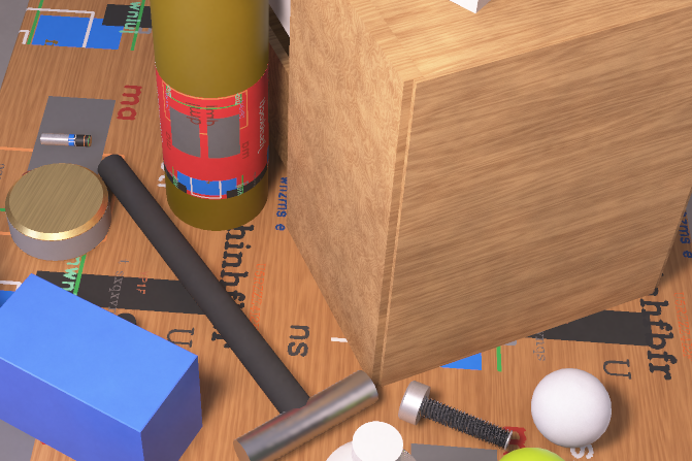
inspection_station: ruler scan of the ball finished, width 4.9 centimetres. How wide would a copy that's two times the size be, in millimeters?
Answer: 98 millimetres.
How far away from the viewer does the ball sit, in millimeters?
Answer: 808 millimetres.
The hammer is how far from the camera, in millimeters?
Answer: 875 millimetres.
